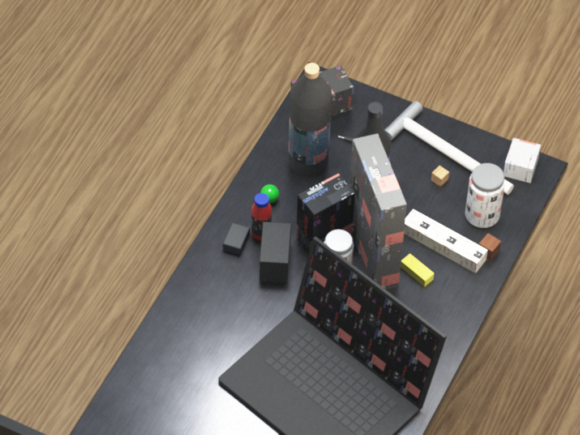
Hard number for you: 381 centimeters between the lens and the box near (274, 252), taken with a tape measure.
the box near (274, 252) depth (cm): 381
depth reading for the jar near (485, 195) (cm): 384
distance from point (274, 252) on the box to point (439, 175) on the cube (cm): 35
